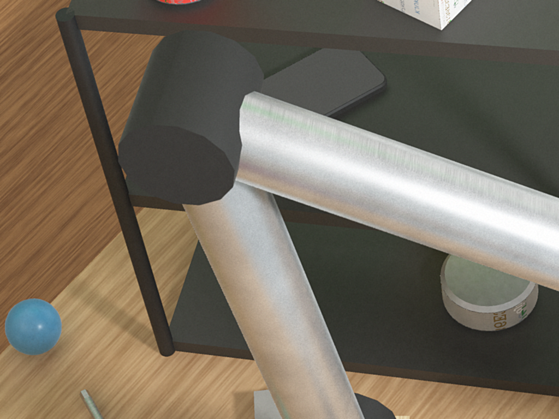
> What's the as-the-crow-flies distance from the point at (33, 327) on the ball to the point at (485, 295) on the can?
Roughly 40.4 centimetres.
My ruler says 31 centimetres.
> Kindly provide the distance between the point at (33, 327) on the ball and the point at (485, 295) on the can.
31 centimetres, as you mentioned.
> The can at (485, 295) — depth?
125.9 centimetres from the camera.
